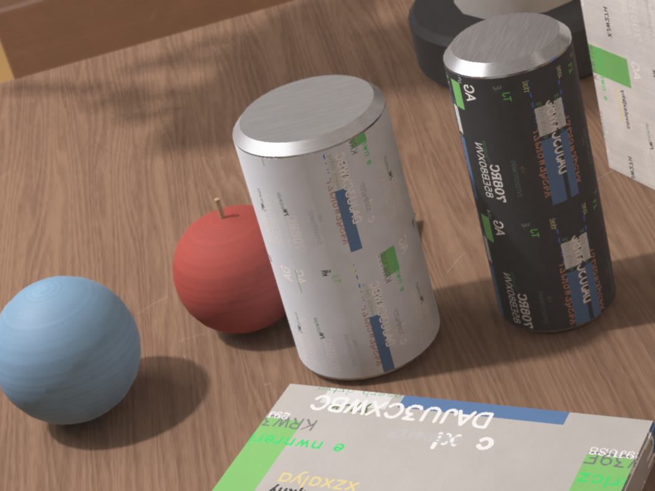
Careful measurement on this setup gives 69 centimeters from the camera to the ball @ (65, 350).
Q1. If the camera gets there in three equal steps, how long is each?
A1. 23 centimeters

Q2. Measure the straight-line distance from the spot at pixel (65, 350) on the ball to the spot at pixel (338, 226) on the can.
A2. approx. 12.9 centimeters

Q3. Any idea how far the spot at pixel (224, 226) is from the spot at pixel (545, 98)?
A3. approx. 17 centimeters

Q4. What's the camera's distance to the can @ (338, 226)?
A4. approx. 66.1 centimeters

